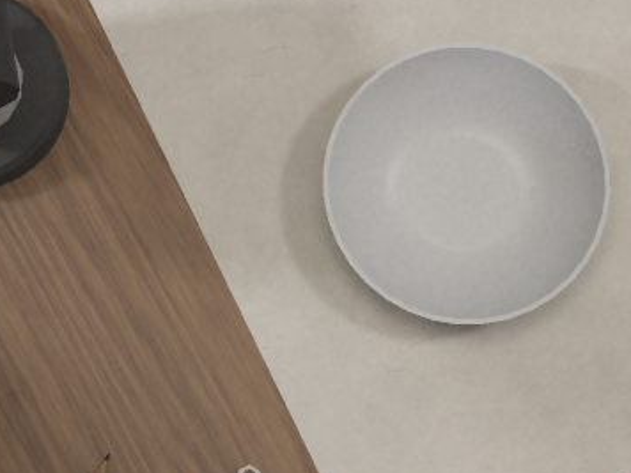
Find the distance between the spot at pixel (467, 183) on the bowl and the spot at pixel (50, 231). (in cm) 25.5 centimetres
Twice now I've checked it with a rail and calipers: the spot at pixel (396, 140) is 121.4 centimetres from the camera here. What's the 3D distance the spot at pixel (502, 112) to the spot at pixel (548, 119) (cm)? 2.9 centimetres
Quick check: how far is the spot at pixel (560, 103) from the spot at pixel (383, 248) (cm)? 13.7 centimetres
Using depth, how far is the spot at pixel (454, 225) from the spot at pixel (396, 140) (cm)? 6.3 centimetres
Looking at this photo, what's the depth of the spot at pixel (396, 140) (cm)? 121.4 centimetres
